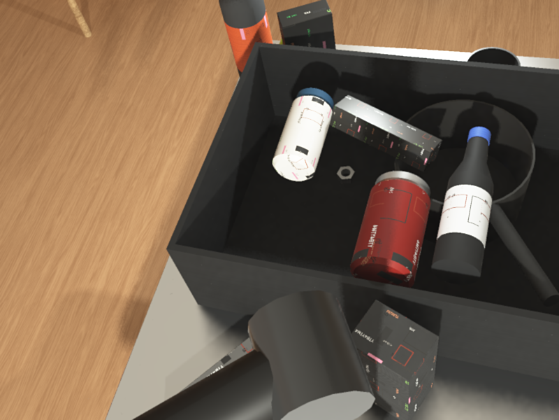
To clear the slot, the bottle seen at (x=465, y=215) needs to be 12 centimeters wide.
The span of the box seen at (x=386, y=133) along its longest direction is 16.6 centimeters.
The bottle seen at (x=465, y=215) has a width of 5.8 centimeters.
